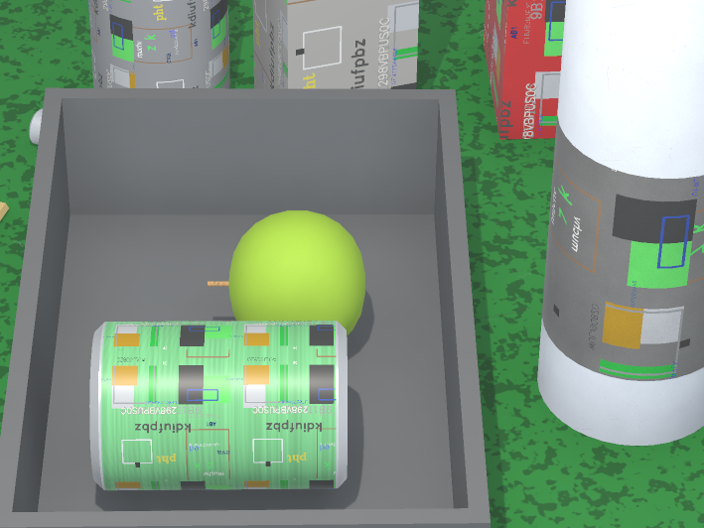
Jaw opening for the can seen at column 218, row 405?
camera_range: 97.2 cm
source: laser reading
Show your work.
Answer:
Depth = 97.2 cm (from the question)
Edges: (218, 322), (218, 488)
Apparent span = 488 - 322 = 166 px
Focal length ~ 2600 px
Actual span = depth * apparent span / focal length = 97.2 * 166 / 2600 = 6.2 cm
